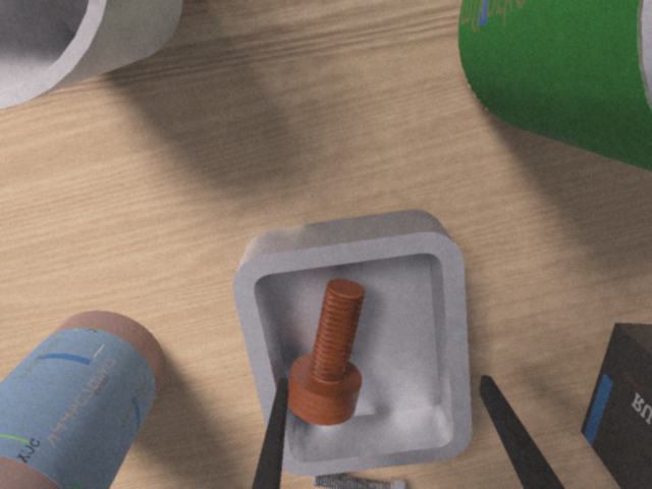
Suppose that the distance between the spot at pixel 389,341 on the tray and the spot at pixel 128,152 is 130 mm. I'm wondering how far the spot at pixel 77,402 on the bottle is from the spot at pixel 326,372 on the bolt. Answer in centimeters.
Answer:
8.7 cm
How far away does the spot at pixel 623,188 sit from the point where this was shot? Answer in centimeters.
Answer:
18.1 cm
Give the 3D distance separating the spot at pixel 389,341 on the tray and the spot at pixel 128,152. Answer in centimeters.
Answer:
13 cm
